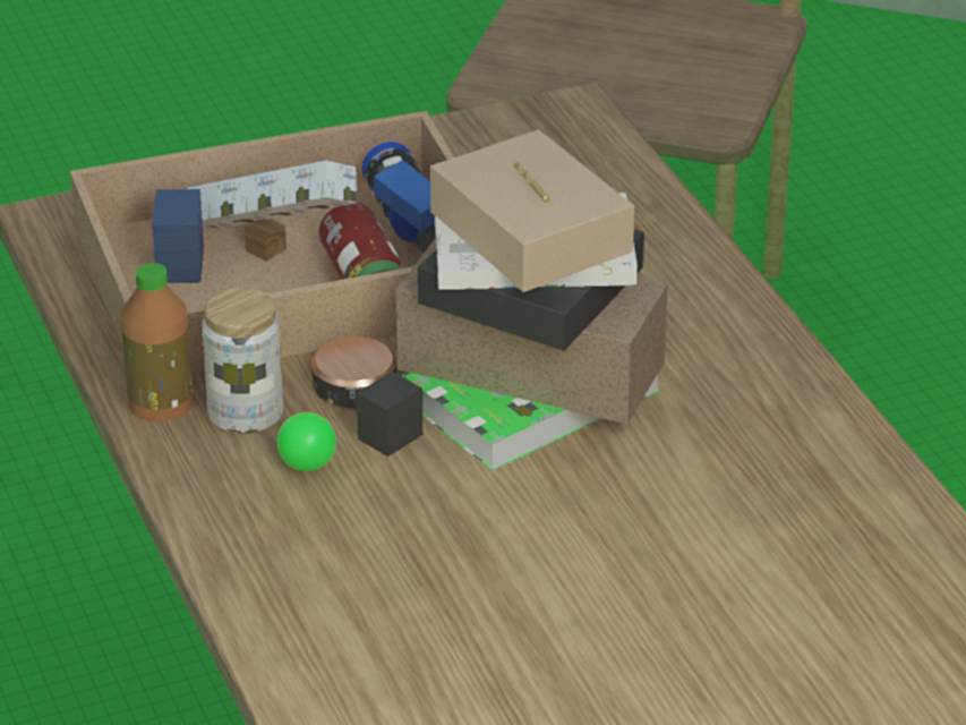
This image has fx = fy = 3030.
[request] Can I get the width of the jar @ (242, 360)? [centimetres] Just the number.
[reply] 7
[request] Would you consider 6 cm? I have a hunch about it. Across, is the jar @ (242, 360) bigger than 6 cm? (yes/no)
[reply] Yes.
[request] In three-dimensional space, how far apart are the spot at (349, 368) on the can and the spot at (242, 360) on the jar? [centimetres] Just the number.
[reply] 13
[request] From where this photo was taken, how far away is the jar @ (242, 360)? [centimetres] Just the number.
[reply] 293
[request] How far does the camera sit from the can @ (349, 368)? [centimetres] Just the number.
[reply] 302
